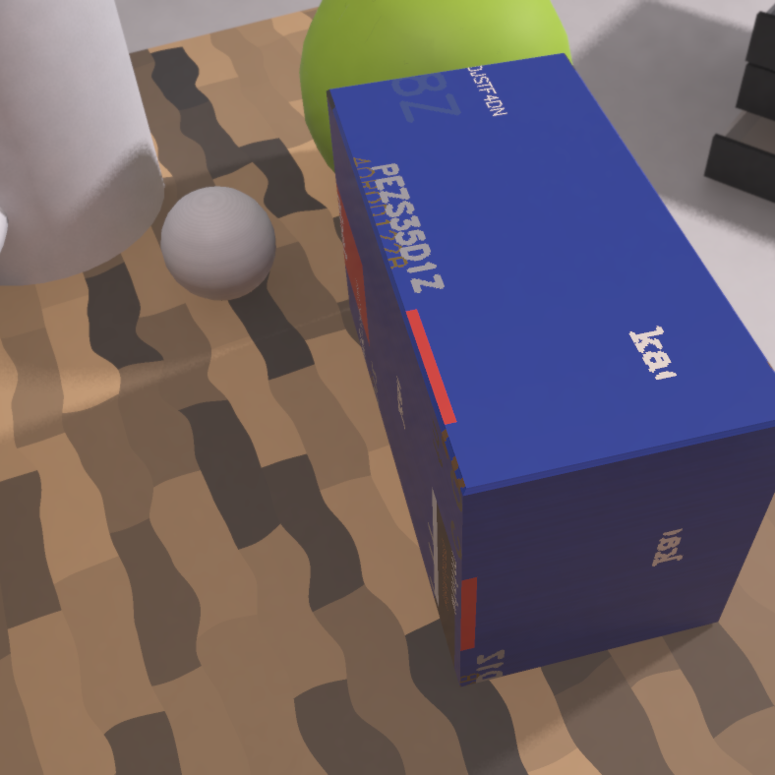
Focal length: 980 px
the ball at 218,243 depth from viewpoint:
26.8 cm
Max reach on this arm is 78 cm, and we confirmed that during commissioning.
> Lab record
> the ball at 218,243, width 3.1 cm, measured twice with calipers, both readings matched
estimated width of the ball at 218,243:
3.1 cm
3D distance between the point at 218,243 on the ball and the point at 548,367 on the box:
12.7 cm
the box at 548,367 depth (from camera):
17.1 cm
